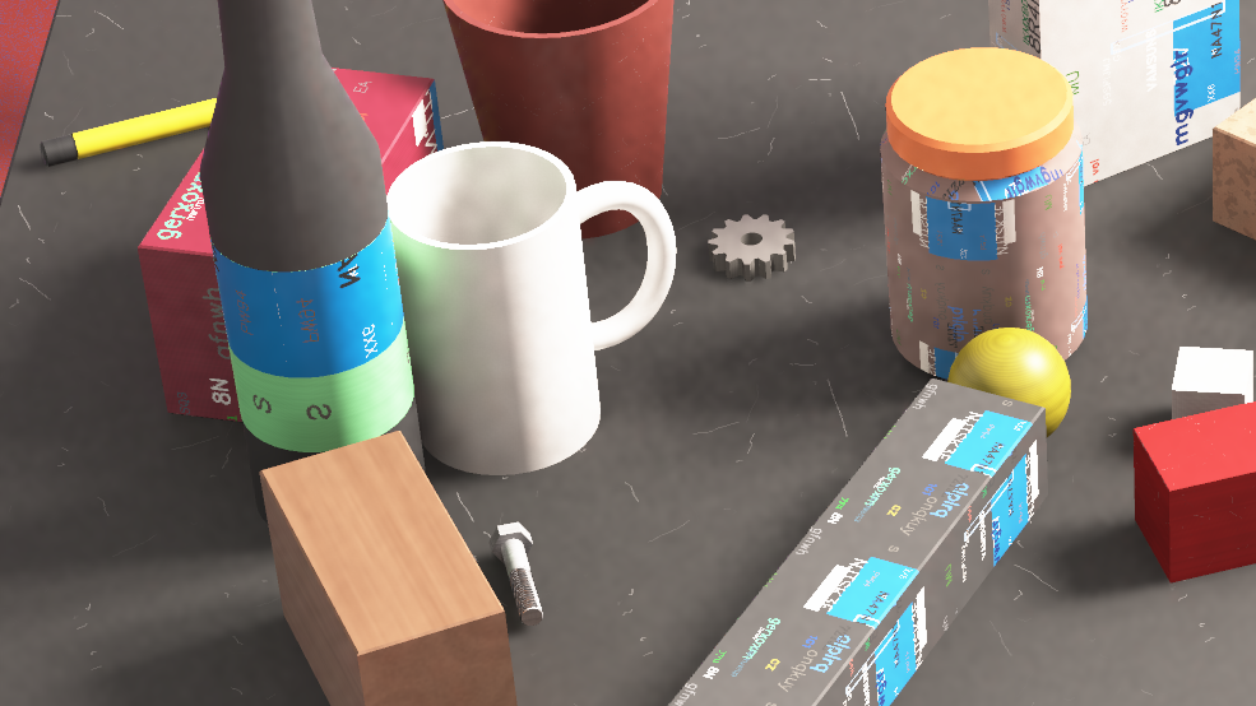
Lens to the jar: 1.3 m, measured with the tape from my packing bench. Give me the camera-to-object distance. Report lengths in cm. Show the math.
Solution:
Distance from the camera ~ 130.0 cm, as given
Answer: 130.0 cm
